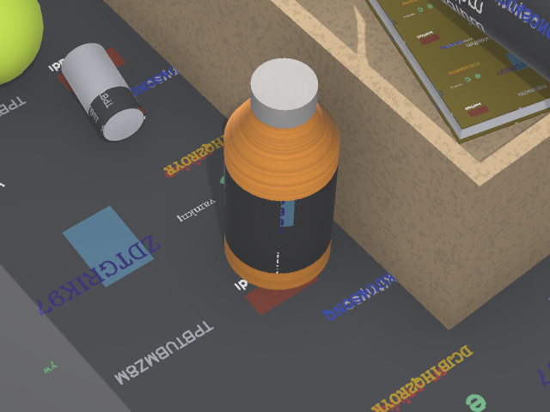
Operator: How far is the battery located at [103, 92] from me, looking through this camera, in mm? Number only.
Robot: 845
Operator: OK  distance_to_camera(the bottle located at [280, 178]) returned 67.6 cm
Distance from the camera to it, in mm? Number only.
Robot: 676
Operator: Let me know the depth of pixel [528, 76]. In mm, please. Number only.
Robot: 802
